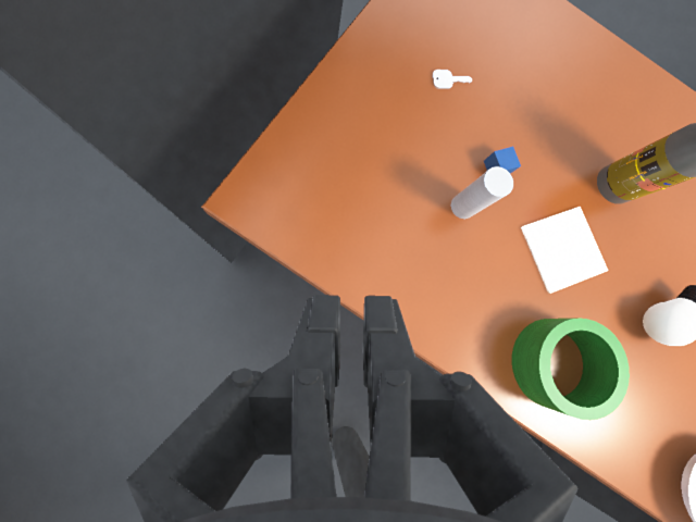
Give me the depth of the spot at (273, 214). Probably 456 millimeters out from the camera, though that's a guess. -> About 398 millimeters.
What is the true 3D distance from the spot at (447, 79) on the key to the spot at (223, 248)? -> Around 773 millimeters, point to point.
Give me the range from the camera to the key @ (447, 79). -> Maybe 451 millimeters.
